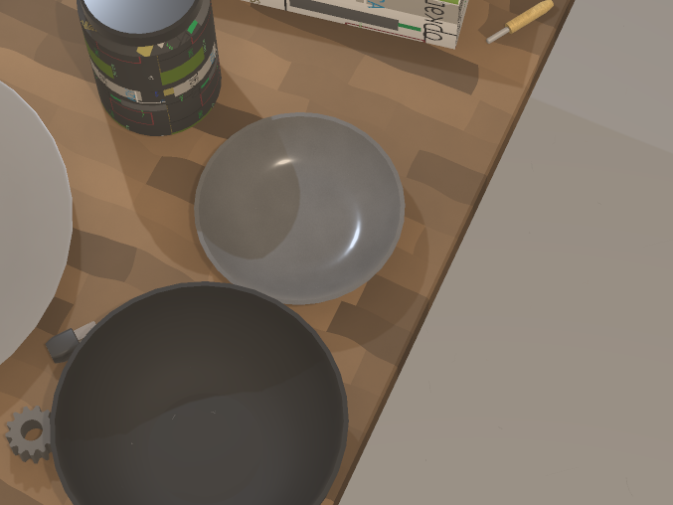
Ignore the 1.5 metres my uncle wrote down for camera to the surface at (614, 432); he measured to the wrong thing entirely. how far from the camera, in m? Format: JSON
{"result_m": 2.15}
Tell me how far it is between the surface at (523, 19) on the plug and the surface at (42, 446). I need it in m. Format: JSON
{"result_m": 0.44}
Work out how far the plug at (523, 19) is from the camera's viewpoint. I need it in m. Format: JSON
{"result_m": 1.4}
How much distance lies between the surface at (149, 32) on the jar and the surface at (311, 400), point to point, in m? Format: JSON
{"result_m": 0.25}
